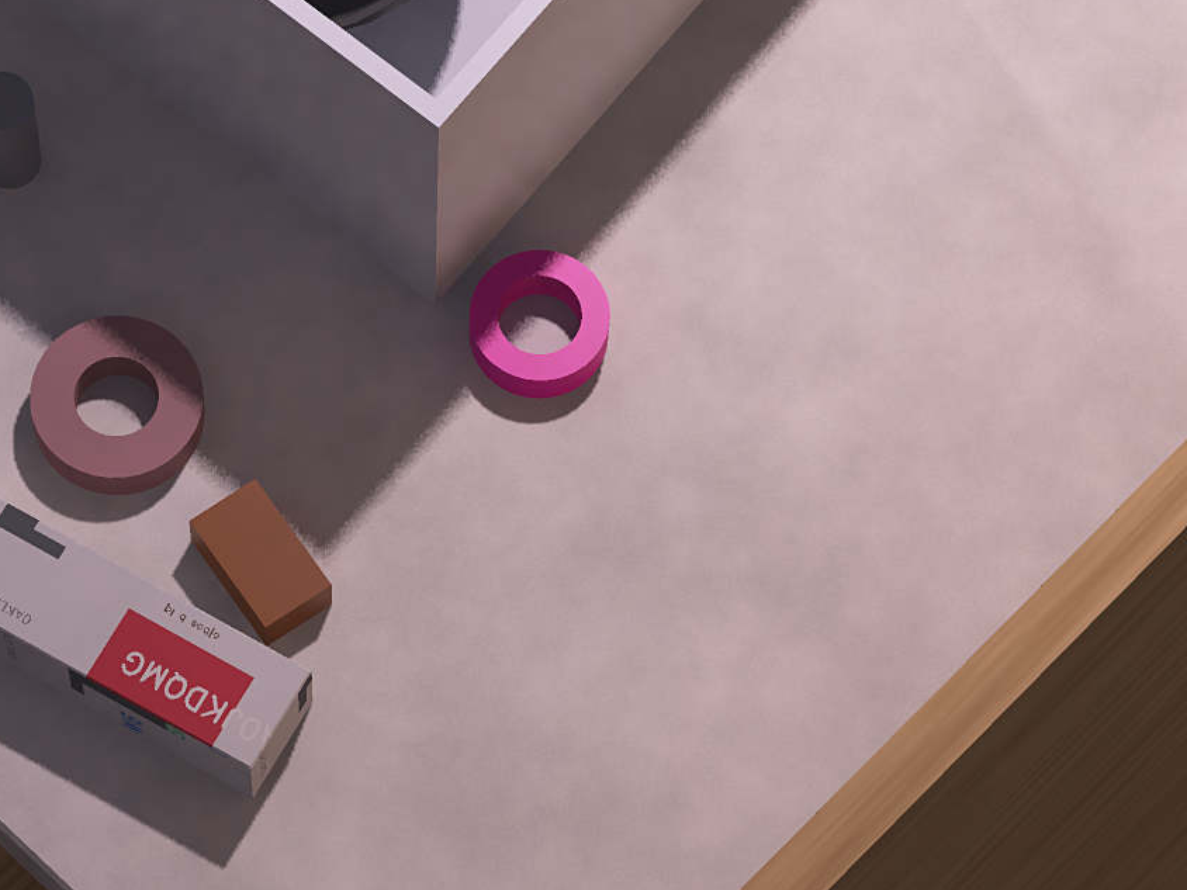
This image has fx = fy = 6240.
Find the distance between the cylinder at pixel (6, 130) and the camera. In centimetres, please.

234

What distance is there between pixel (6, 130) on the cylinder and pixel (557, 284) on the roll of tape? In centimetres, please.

22

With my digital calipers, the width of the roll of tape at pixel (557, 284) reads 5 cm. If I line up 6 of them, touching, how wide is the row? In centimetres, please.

30

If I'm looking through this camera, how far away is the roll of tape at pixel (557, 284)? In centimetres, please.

227

